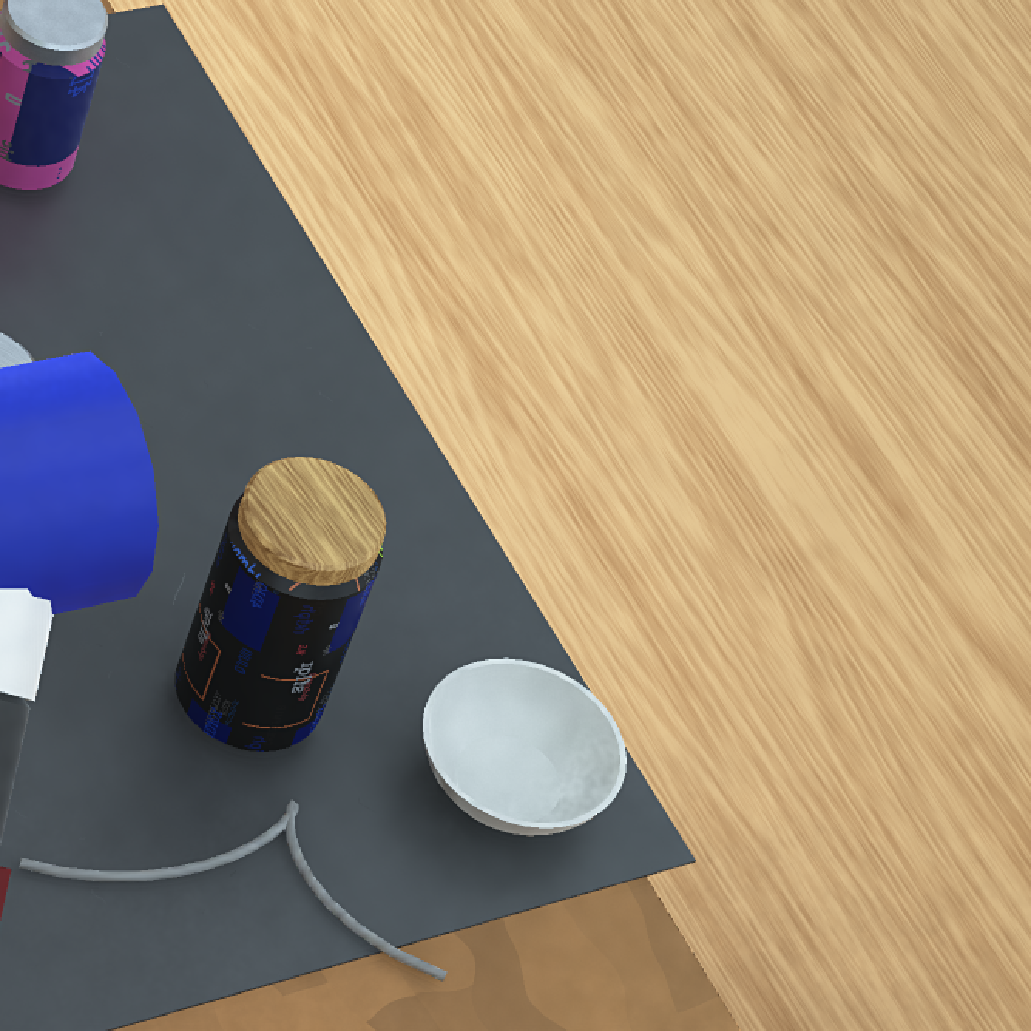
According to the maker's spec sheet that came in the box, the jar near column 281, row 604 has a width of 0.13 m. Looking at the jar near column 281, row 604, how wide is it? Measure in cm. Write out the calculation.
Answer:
Physical span ≈ 13.0 cm, as given
No estimate is needed, so the answer is 13.0 cm.
